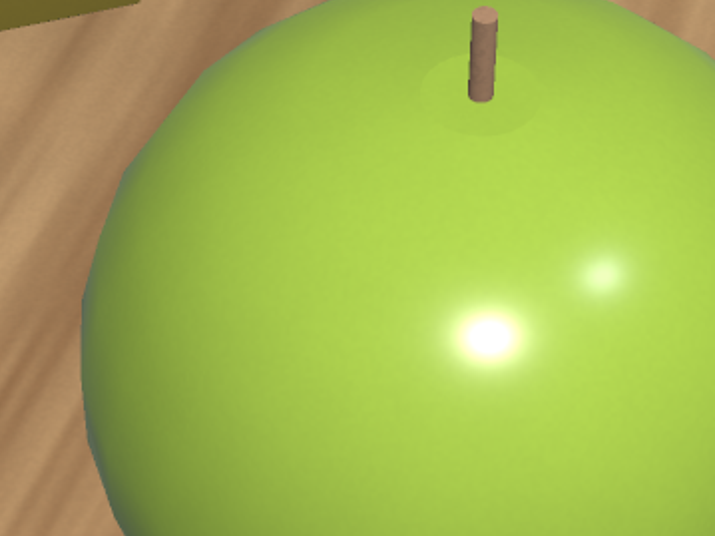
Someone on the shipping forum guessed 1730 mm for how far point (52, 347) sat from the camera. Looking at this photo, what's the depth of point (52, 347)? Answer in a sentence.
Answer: The camera depth at point (52, 347) is 336 mm.
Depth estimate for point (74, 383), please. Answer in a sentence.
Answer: The camera depth at point (74, 383) is 332 mm.
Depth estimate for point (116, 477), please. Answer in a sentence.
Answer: Relative to the camera, point (116, 477) sits at a depth of 269 mm.
